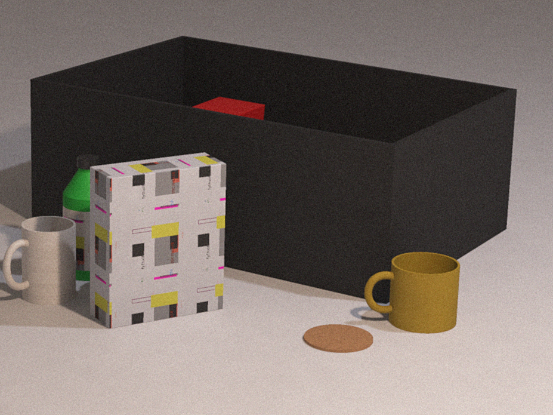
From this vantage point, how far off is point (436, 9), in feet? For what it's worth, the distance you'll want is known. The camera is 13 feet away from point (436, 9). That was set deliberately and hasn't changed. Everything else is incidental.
13 feet
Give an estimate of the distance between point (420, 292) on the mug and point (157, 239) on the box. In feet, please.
1 foot
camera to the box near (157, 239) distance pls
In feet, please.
6.6 feet
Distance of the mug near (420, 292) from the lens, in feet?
6.6 feet
